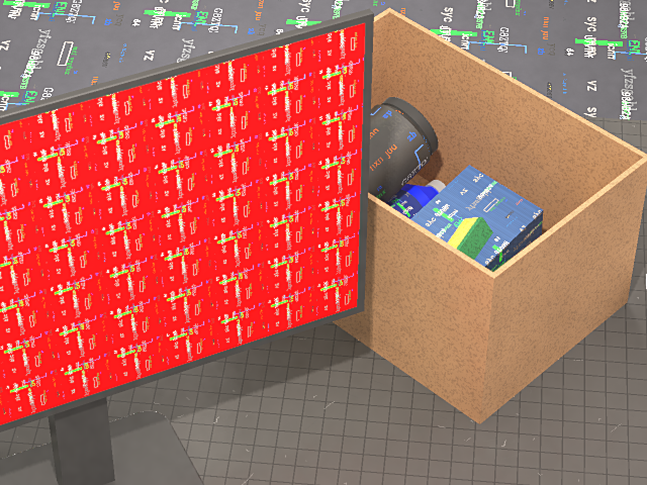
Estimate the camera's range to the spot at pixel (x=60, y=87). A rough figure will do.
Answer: 3.6 m
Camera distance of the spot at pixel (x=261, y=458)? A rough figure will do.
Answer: 2 m
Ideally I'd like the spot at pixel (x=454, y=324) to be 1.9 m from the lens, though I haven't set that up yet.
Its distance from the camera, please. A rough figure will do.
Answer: 2 m
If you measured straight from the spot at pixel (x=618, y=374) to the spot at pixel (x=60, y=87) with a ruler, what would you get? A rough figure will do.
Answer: 1.8 m
